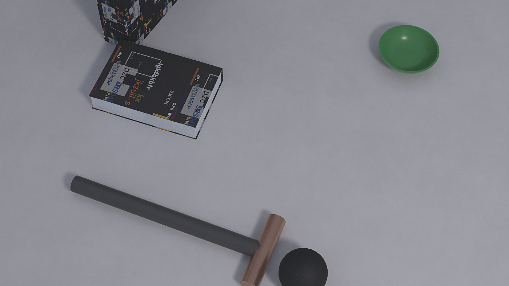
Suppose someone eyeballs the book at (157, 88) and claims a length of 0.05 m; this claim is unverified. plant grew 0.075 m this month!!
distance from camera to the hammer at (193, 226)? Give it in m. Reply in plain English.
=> The depth is 1.161 m.
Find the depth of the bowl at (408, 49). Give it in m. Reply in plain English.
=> 1.364 m from the camera.
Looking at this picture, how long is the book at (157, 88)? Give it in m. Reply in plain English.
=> Approximately 0.178 m.
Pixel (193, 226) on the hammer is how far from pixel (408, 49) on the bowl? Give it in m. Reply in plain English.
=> My estimate is 0.48 m.
